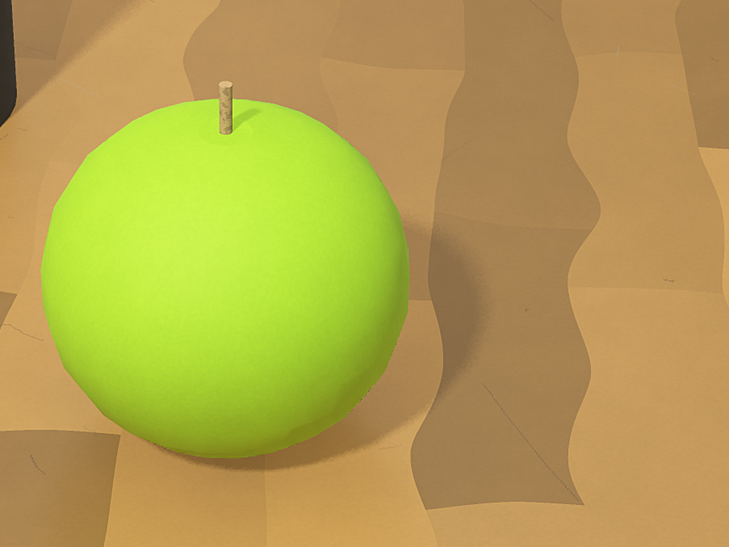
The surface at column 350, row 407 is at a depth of 18.6 inches.
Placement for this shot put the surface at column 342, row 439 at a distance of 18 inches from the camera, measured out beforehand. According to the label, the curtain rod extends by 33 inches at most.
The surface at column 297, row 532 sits 17.1 inches from the camera.
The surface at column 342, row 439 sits 18 inches from the camera.
